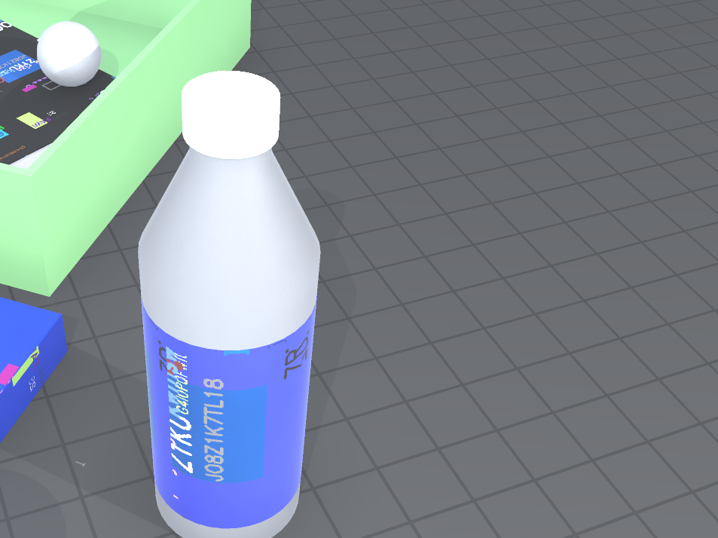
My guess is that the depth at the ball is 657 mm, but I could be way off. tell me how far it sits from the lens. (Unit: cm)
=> 60.8 cm
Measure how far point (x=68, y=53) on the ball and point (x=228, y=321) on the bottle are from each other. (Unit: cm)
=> 35.1 cm
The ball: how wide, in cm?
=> 3.8 cm
